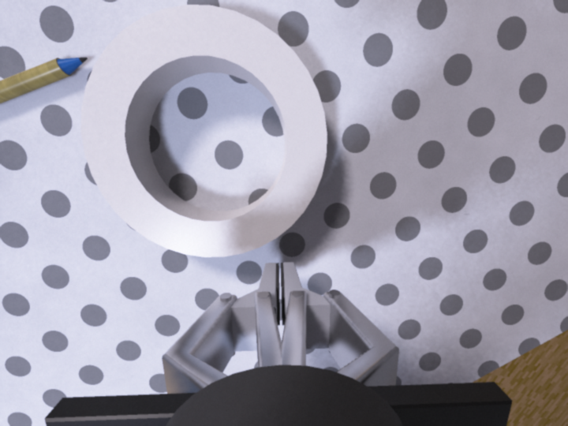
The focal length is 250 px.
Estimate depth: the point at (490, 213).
161 millimeters
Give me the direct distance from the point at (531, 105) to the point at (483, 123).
29 millimeters
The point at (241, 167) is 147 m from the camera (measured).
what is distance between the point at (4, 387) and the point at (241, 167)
222 millimeters
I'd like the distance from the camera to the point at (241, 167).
147 m can't be right. It looks like about 147 millimeters.
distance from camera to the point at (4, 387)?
173 millimeters
